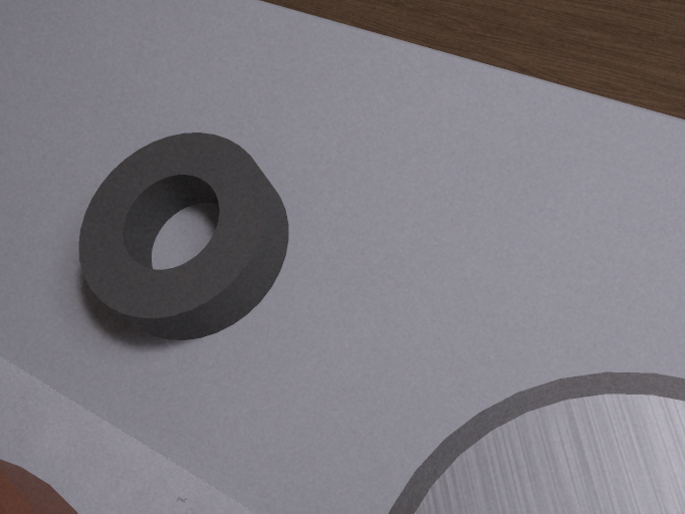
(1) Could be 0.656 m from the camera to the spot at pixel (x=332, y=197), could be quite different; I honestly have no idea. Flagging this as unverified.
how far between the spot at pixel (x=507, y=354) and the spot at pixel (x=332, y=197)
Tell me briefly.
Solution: That's roughly 0.074 m.
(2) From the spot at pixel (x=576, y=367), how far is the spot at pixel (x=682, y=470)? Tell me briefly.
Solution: Somewhere around 0.133 m.
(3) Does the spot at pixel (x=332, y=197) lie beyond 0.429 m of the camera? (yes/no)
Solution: No.
